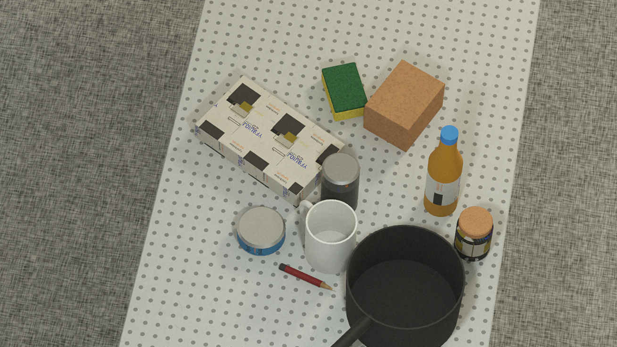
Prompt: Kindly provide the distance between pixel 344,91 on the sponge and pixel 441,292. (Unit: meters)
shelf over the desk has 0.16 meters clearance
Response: 0.43 meters

